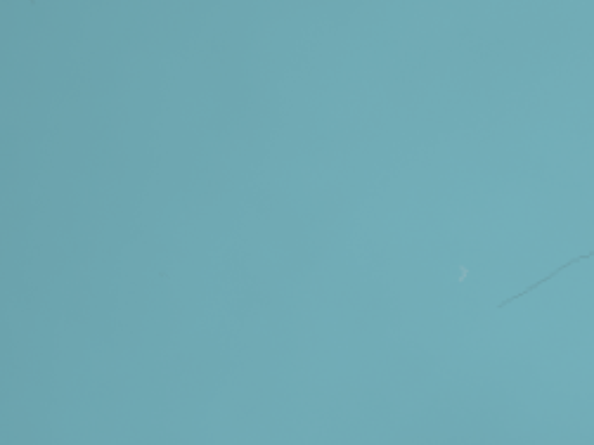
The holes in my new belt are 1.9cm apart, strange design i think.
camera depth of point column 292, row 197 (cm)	20.4
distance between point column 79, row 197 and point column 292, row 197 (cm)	6.2
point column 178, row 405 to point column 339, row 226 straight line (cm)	6.2
